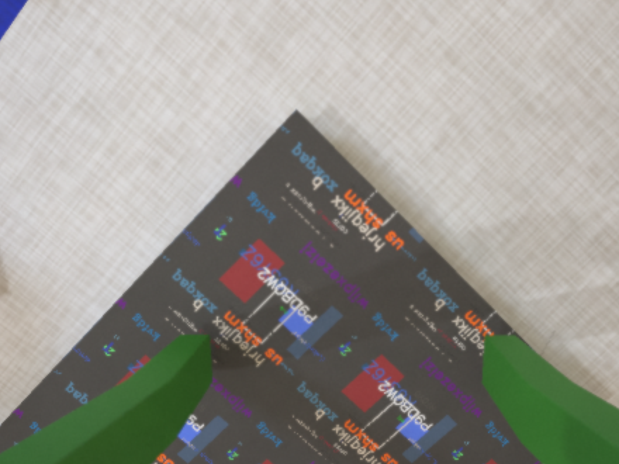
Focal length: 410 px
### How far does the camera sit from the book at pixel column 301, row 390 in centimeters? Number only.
13.6

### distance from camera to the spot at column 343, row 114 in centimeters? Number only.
13.2

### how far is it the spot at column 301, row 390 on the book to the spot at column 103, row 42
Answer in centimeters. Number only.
12.9

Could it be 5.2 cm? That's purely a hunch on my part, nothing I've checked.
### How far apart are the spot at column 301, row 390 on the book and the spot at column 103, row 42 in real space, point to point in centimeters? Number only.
12.9

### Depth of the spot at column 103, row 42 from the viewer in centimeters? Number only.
13.3

